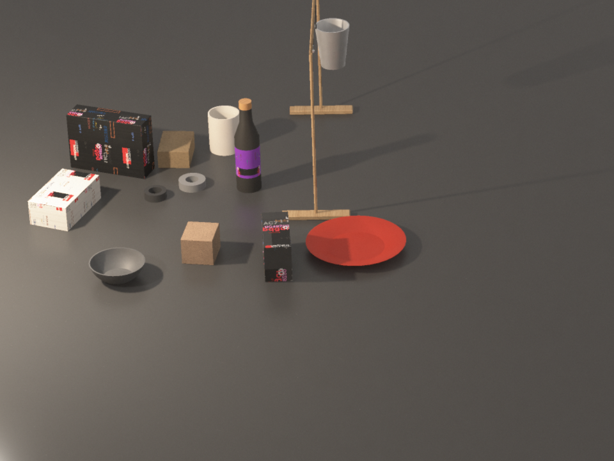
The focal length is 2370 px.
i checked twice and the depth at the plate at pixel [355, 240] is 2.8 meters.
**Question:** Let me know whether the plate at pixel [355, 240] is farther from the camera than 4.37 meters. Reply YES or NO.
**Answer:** NO

